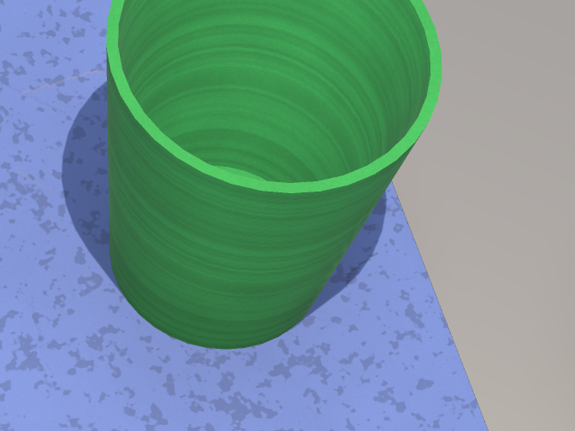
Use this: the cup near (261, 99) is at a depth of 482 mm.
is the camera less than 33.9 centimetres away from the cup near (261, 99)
nope
